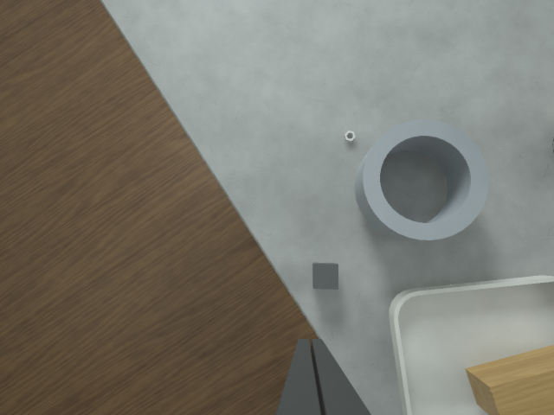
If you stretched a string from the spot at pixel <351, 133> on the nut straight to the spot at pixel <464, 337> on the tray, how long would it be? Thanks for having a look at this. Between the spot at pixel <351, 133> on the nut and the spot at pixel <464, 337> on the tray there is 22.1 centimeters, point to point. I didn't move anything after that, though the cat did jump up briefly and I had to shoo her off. 22.1 centimeters
